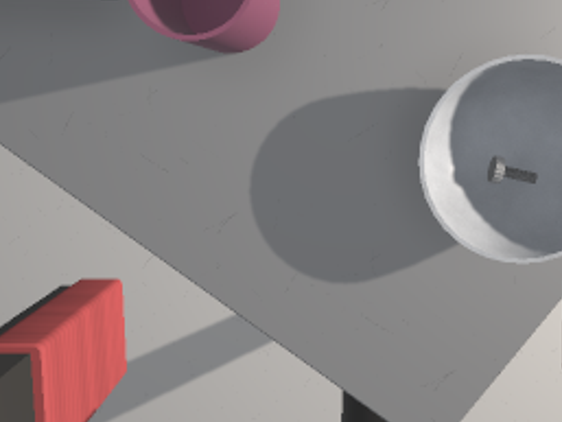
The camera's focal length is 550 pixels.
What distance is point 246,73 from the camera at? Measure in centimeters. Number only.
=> 39.5
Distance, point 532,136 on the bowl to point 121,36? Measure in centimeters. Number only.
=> 30.4
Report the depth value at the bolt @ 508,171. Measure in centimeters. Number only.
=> 37
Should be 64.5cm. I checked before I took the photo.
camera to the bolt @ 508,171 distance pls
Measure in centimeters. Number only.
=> 64.5
